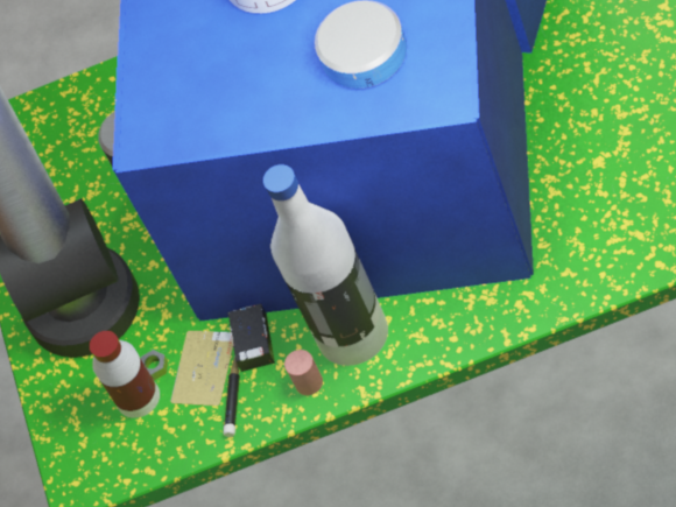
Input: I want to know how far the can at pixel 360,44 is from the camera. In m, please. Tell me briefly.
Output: The depth is 2.58 metres.
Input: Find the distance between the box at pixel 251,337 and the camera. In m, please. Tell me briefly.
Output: It's 2.8 metres away.
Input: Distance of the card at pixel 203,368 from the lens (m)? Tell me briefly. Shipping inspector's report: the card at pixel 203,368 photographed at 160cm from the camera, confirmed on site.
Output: The depth is 1.6 metres.
